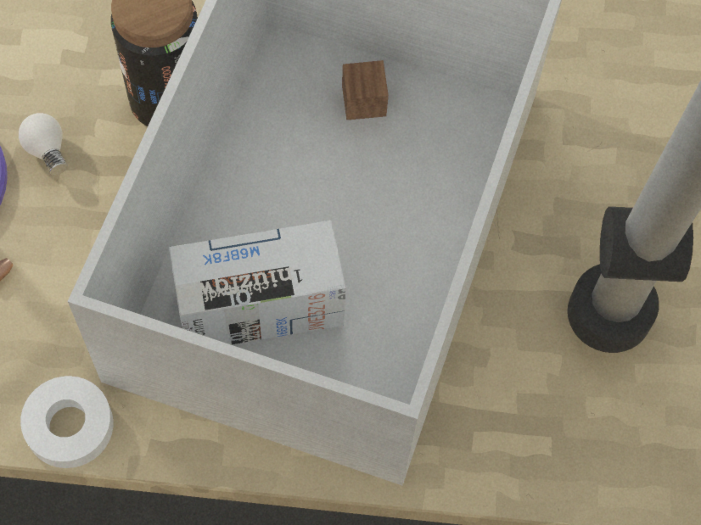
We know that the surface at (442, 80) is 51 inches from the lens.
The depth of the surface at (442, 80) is 51 inches.
